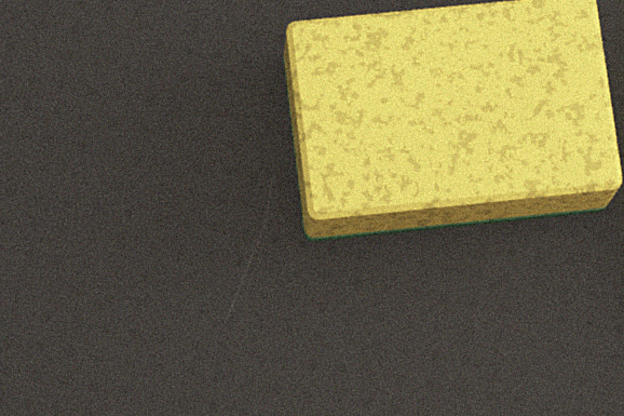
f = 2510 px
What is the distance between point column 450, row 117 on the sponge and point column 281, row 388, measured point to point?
0.113 m
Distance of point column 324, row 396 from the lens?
0.888 m
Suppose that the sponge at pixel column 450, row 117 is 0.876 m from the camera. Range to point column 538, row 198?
0.874 m
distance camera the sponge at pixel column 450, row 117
0.876 m
